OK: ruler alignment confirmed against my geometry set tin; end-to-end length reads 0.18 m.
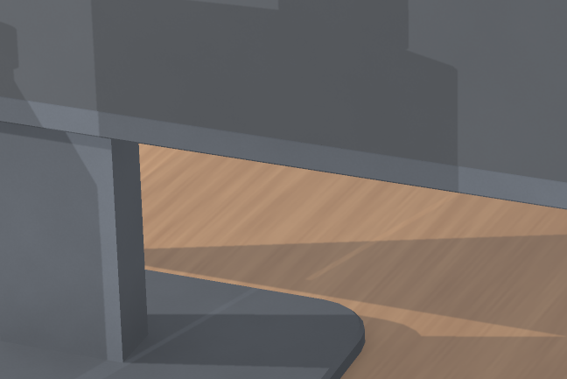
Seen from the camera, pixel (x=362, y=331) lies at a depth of 1.38 m.
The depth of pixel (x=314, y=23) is 1.24 m.
